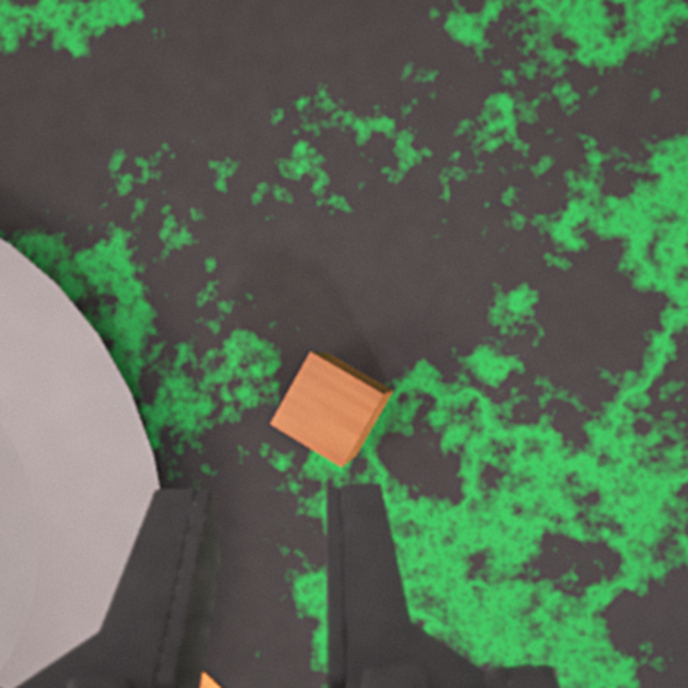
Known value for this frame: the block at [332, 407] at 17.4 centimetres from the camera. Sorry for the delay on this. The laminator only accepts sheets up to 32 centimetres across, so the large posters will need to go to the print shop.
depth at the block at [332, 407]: 17.4 centimetres.
